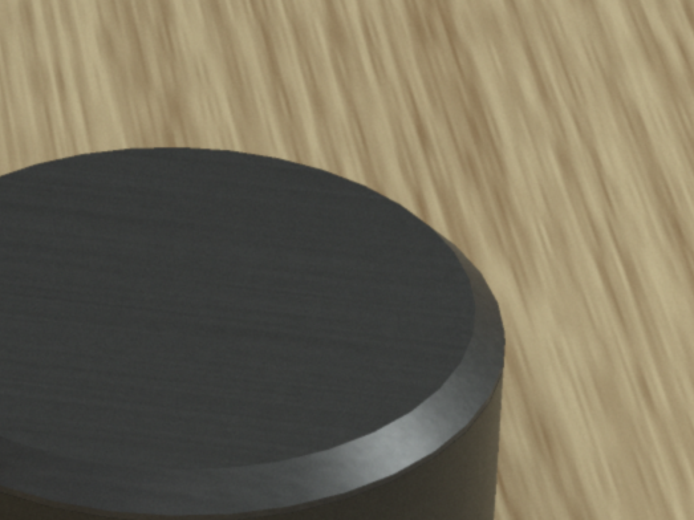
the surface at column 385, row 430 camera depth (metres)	0.623
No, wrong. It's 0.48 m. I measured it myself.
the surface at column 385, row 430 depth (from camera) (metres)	0.48
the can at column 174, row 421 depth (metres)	0.48
